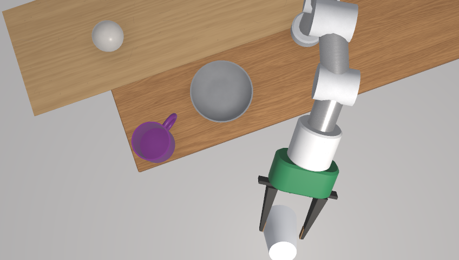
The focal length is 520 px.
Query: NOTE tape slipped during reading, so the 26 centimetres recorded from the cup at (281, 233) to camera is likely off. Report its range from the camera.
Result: Around 87.7 centimetres.
